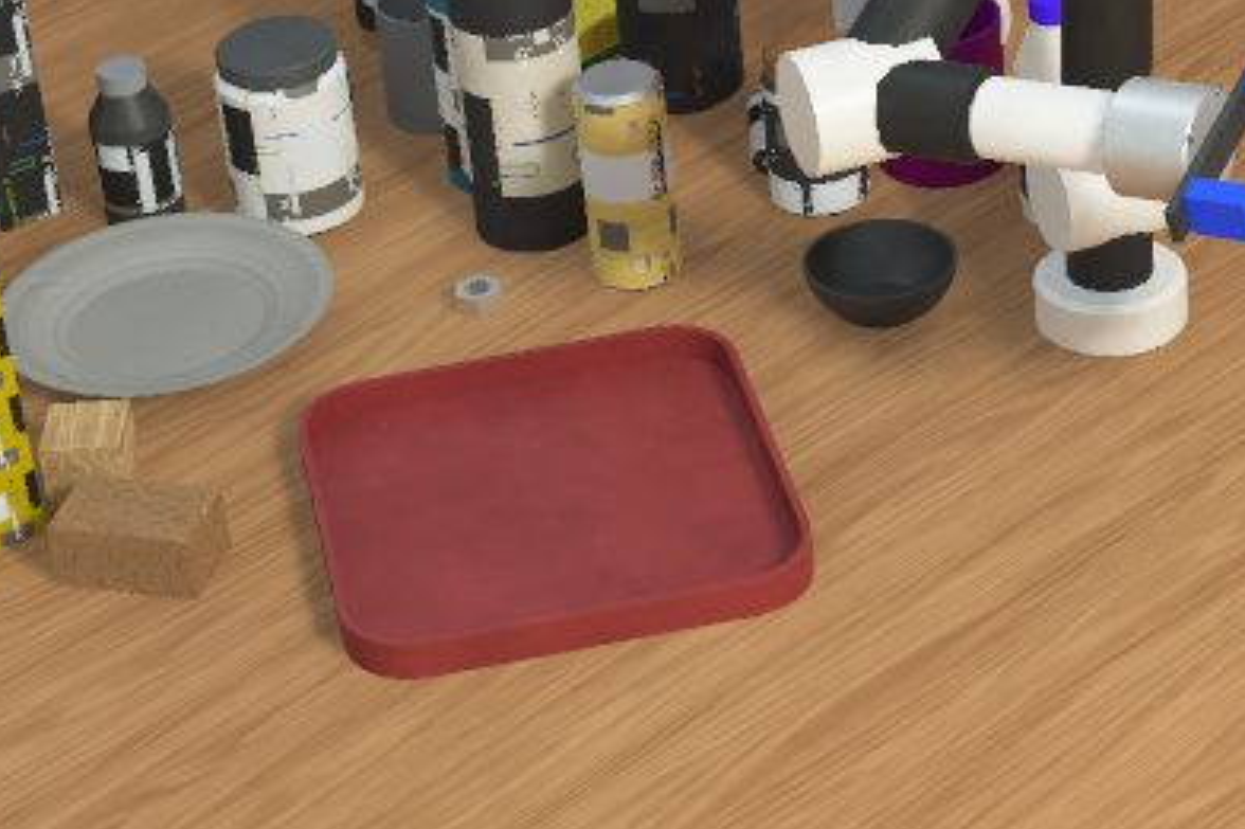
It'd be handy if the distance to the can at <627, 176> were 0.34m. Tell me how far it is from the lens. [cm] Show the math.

Actual span ≈ 14.1 cm
Edges: (614, 60), (640, 291)
Span in the image = sqrt((640 - 614)^2 + (291 - 60)^2) = 232 px
Focal length ≈ 3850 px
Distance from the camera = focal length * actual span / span in the image = 3850 * 14.1 / 232 = 234.0 cm
